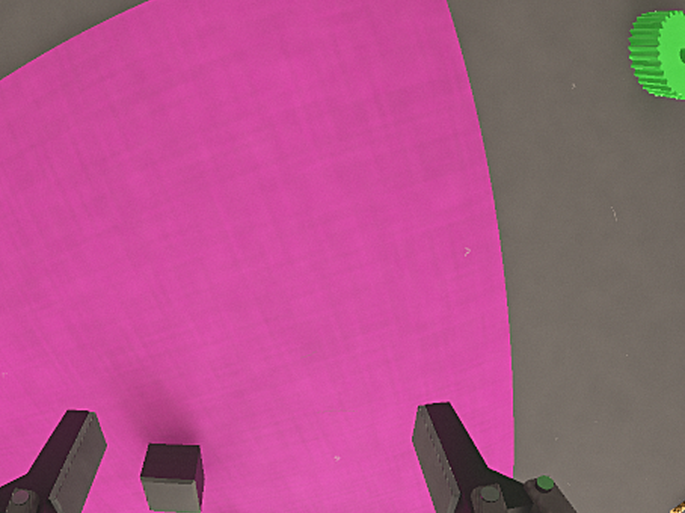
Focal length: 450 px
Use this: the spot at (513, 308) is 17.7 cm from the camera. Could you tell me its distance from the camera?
The depth is 17.7 cm.
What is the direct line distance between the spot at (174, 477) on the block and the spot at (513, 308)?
Straight line: 15.5 cm.
